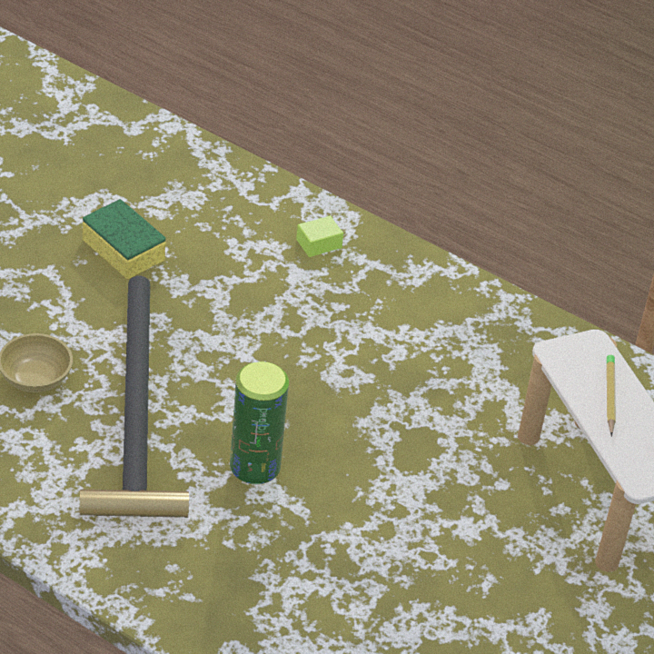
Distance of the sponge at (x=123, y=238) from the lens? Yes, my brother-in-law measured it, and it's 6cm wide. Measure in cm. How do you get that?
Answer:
Physical size ≈ 6.0 cm, as given
Edges: (105, 259), (142, 217)
Apparent size = √((142 − 105)² + (259 − 217)²) = 56 px
Focal length ≈ 2080 px
Distance from the camera = focal length × physical size / apparent size = 2080 × 6.0 / 56 = 222.9 cm
